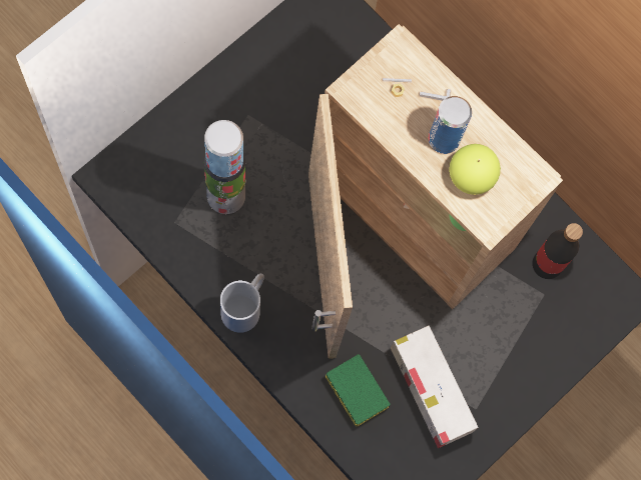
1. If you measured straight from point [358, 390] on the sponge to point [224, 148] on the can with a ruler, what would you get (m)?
0.54 m
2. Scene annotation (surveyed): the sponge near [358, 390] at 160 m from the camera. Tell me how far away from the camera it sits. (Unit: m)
160 m can't be right. It looks like about 2.65 m.
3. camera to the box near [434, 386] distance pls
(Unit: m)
2.63 m
